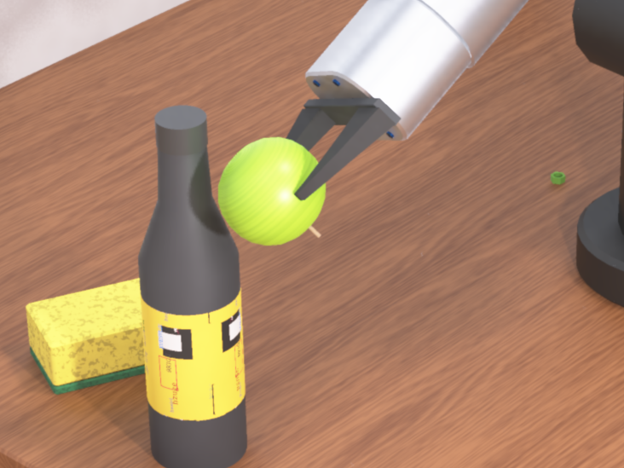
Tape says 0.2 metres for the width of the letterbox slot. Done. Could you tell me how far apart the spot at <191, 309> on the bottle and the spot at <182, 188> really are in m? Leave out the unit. 0.07
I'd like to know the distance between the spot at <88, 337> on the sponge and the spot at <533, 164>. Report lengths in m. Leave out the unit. 0.42
